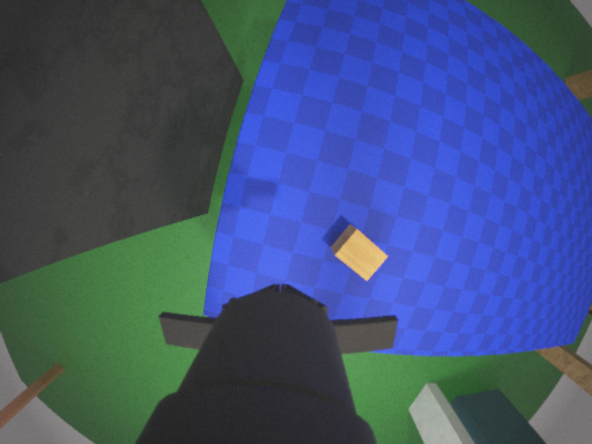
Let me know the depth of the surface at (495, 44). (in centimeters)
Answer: 26.2 centimeters
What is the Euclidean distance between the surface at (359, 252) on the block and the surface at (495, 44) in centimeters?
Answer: 49.4 centimeters
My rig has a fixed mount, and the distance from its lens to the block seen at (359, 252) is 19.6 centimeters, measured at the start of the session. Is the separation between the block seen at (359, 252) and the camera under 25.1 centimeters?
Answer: yep
